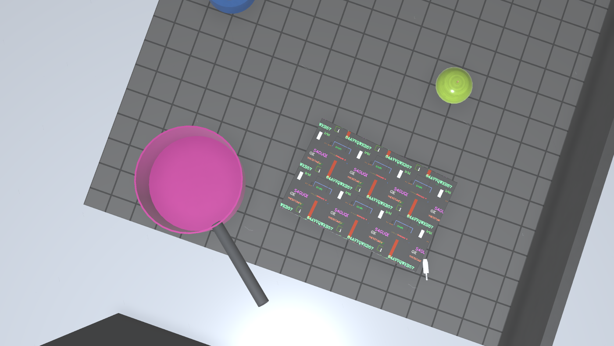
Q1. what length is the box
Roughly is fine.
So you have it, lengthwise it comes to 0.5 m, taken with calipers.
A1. 0.5 m.

